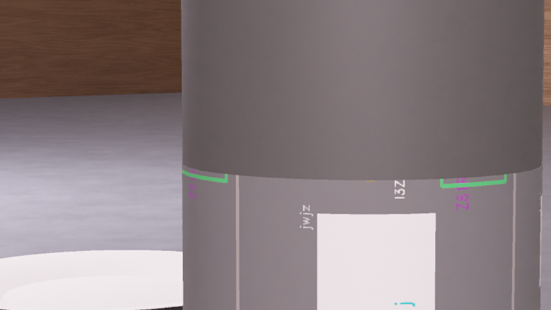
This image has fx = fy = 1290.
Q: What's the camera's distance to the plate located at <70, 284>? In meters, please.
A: 0.93 metres
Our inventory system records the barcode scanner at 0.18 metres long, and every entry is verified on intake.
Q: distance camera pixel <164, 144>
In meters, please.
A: 2.293 metres
